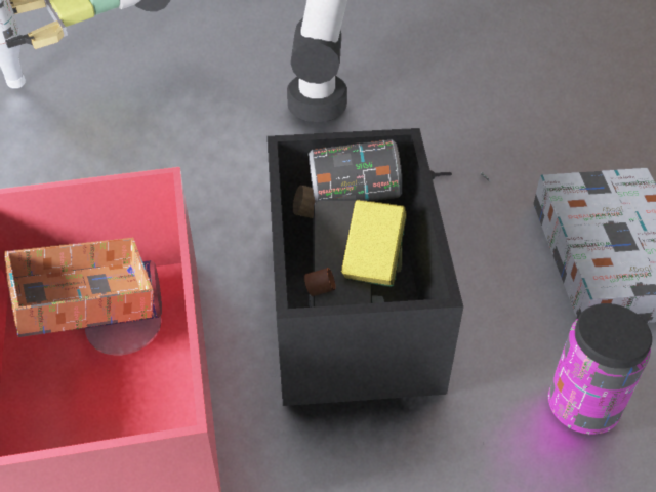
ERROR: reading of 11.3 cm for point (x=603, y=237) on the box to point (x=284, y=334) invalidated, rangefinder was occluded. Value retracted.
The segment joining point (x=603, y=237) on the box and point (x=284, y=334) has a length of 47.7 cm.
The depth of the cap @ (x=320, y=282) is 97.9 cm.
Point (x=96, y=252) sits 102.8 cm from the camera.
